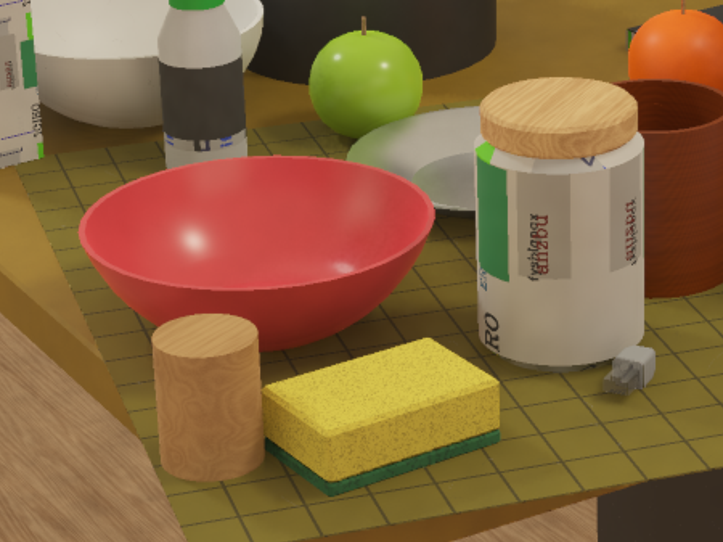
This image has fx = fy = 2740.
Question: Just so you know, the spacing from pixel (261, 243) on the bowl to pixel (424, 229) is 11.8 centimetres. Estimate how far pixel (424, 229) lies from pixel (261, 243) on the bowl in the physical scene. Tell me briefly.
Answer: 11.8 centimetres, going by the figure you gave.

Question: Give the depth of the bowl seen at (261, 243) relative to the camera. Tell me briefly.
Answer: It's 137 centimetres away.

